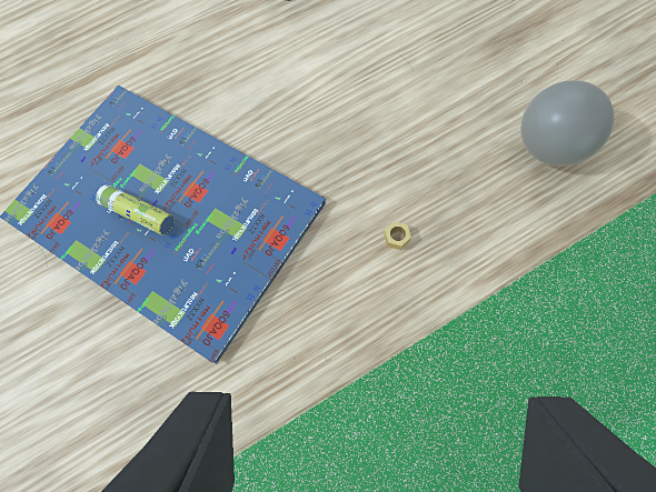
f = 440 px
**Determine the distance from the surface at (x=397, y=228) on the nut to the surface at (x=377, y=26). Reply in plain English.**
A string stretched from the surface at (x=397, y=228) on the nut to the surface at (x=377, y=26) would measure 22.1 cm.

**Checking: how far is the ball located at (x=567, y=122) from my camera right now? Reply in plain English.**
Along the camera's viewing axis, the ball located at (x=567, y=122) is 33.2 cm out.

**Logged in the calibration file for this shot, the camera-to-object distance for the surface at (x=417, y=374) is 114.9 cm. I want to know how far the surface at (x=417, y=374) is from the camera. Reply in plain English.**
Seen from the camera, the surface at (x=417, y=374) lies at a depth of 114.9 cm.

